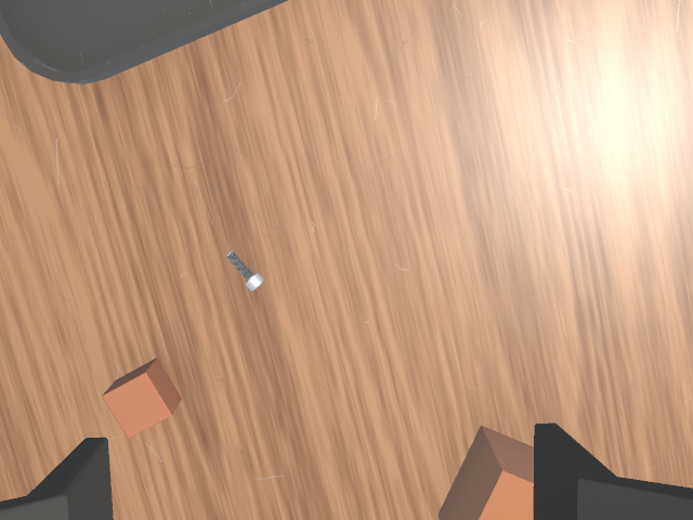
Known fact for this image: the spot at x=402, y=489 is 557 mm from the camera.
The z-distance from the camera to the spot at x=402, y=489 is 557 mm.
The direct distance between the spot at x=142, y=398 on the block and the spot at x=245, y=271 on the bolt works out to 107 mm.
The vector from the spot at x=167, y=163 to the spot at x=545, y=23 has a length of 264 mm.
